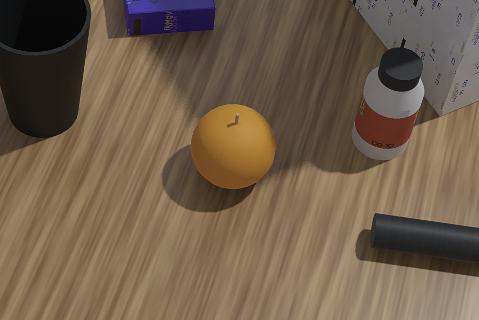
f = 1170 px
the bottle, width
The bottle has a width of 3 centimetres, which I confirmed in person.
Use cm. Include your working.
Physical size ≈ 3.0 cm (as stated)
So the width is 3.0 cm.
